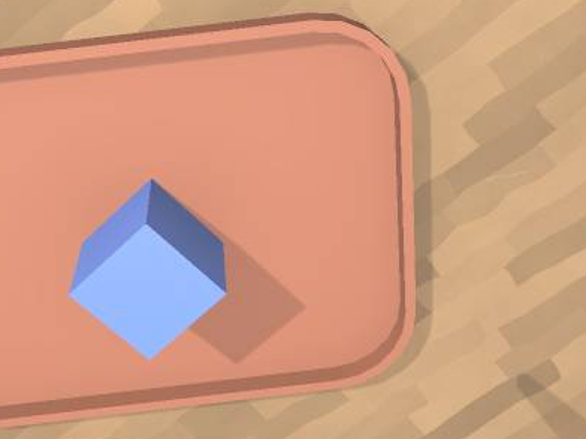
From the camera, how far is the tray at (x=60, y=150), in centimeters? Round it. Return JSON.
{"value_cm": 29}
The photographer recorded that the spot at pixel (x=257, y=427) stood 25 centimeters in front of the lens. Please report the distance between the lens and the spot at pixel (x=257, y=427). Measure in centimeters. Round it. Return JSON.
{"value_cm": 25}
